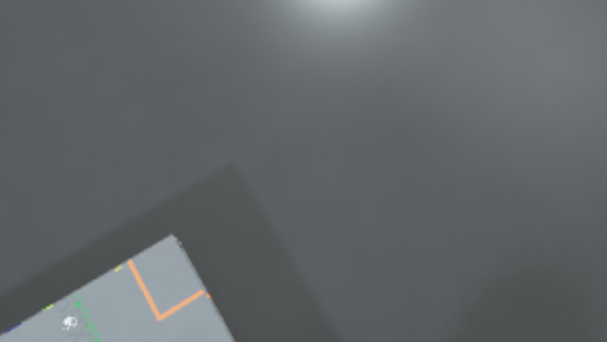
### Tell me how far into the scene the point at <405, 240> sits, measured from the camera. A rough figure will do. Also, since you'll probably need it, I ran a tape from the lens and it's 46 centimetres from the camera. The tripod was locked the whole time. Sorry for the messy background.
46 centimetres

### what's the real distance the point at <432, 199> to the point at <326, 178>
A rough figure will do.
8 centimetres

